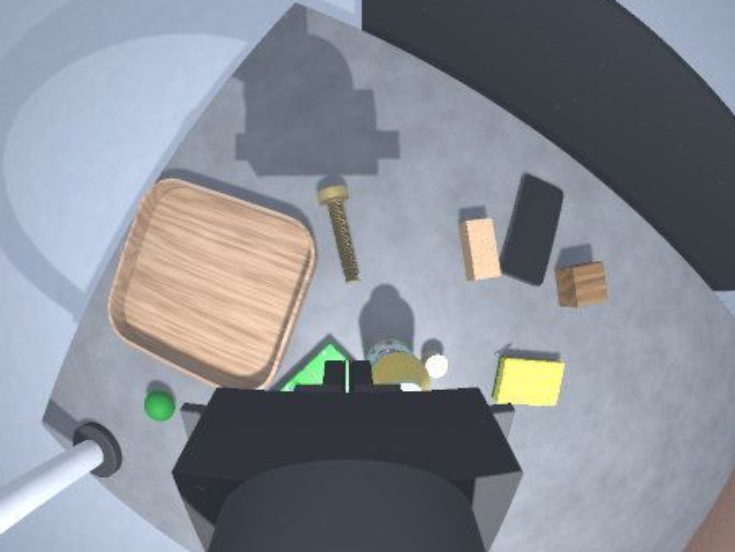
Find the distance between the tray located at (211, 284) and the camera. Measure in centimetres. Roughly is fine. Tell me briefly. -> Along the camera's viewing axis, the tray located at (211, 284) is 45 centimeters out.
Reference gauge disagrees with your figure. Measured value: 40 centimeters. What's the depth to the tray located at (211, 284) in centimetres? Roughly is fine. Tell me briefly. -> Measured from the camera, the tray located at (211, 284) is 40 centimeters away.
